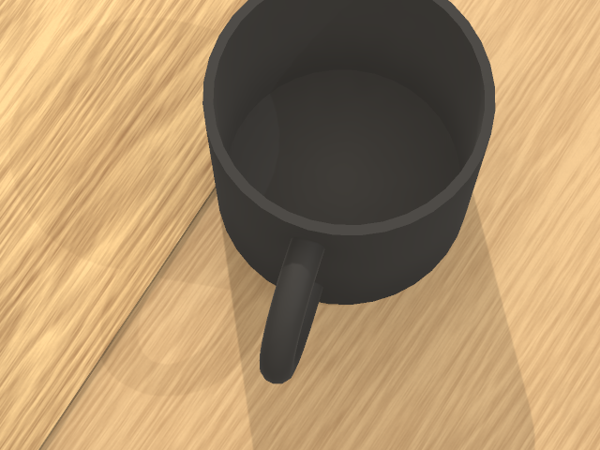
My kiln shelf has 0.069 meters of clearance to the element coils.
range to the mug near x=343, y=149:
0.519 meters
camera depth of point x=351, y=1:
0.477 meters
